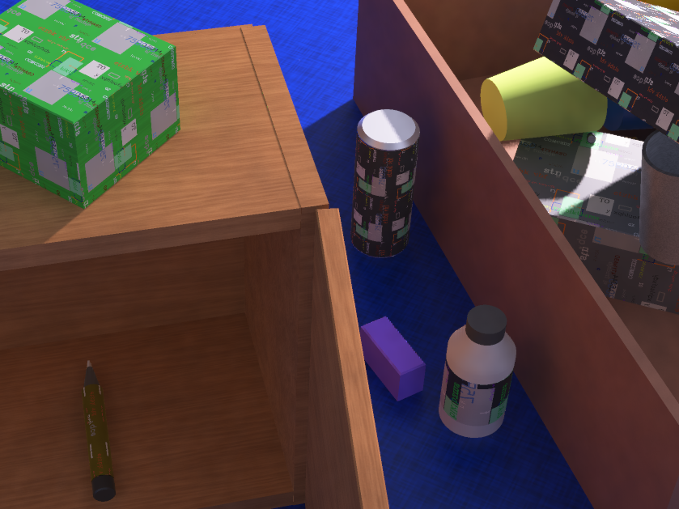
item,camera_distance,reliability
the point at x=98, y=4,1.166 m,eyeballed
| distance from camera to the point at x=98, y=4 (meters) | 1.499 |
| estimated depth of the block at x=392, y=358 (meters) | 1.104 |
